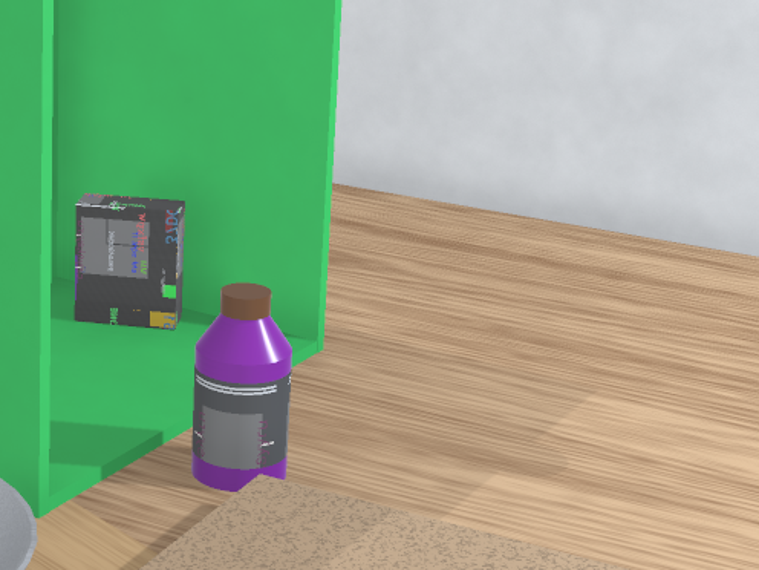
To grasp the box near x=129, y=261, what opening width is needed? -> The box near x=129, y=261: about 7.8 cm.
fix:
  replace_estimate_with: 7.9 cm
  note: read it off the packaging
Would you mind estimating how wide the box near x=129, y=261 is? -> 7.9 cm wide.
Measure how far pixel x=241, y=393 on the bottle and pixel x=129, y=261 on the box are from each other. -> Straight line: 26.5 cm.
